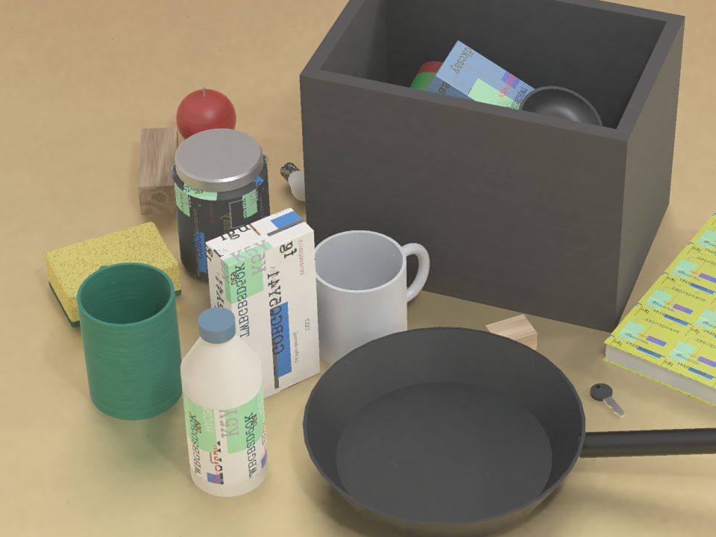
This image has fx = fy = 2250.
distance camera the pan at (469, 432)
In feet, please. approx. 6.4 feet
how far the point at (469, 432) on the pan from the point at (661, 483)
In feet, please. approx. 0.6 feet
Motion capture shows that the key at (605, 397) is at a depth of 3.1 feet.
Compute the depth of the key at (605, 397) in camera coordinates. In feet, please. 3.1 feet
